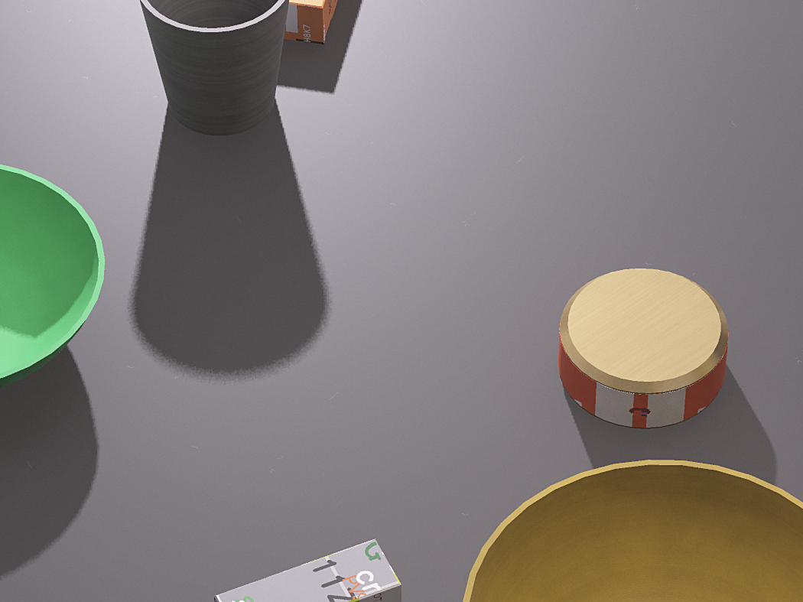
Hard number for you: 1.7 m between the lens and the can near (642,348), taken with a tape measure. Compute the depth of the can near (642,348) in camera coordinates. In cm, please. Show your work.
Distance = 170.0 cm (as stated)
Answer: 170.0 cm
